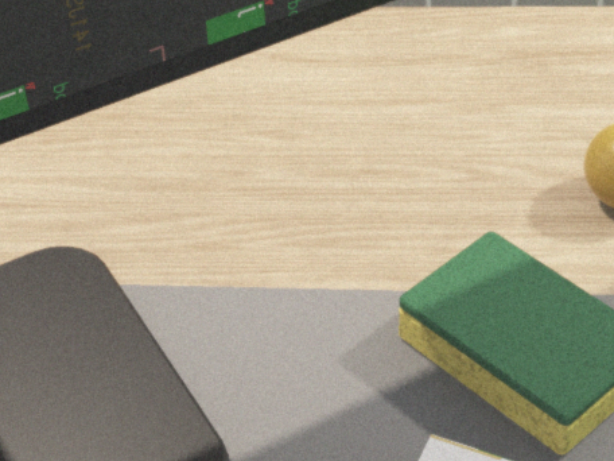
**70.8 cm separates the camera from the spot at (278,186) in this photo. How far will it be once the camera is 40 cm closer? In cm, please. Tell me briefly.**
That would be 30.8 cm.

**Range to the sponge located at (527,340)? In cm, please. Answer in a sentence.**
Seen from the camera, the sponge located at (527,340) lies at a depth of 59.4 cm.

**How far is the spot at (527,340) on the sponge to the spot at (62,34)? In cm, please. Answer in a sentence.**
A string stretched from the spot at (527,340) on the sponge to the spot at (62,34) would measure 23.4 cm.

